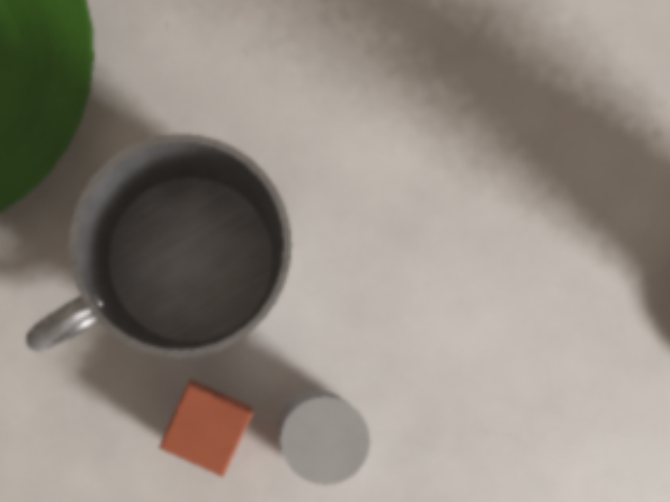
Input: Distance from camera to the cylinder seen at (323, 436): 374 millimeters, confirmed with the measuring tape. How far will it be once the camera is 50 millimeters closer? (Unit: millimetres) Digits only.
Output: 324
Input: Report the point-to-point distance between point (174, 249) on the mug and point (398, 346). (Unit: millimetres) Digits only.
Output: 101
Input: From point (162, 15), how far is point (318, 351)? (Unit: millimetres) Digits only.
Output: 154
